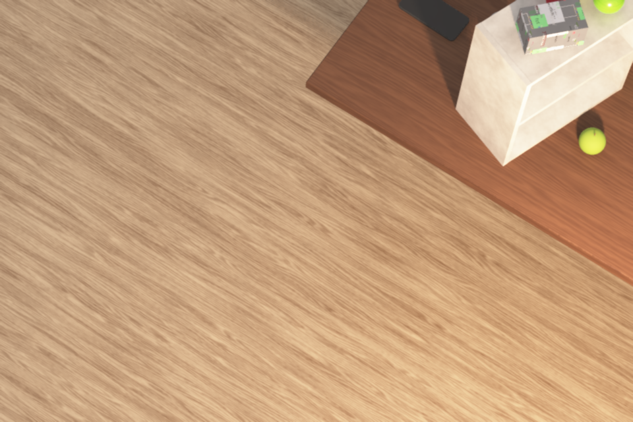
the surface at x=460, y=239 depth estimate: 17ft
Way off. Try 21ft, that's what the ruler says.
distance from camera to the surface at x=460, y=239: 21ft
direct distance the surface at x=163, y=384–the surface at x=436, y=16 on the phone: 5ft
